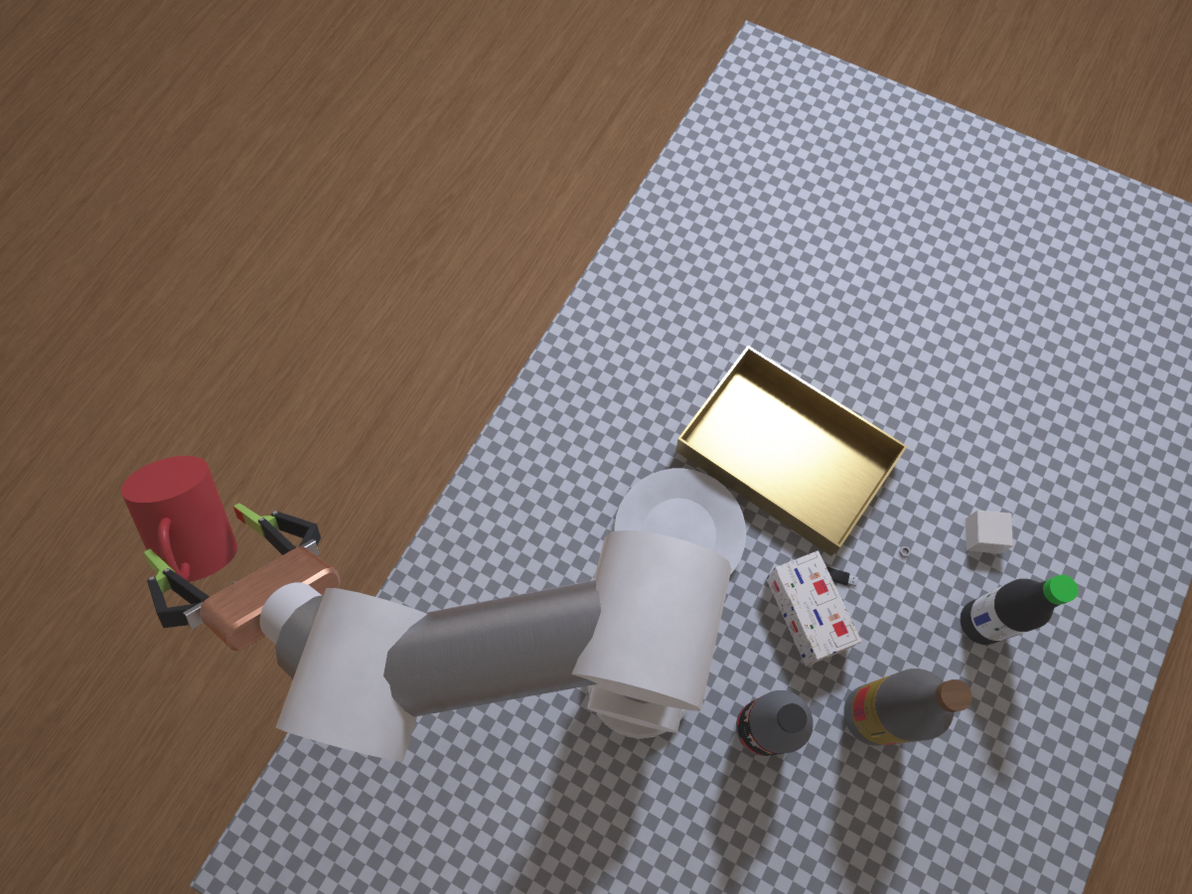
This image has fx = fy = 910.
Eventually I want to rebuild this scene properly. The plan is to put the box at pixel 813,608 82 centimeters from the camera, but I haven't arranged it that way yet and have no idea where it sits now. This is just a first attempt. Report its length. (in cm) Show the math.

Depth ≈ 114.4 cm
Endpoints: (791, 561), (833, 654)
Size in the image = sqrt((833 - 791)^2 + (654 - 561)^2) = 102 px
True size = depth * size in the image / focal length = 114.4 * 102 / 910 = 12.8 cm
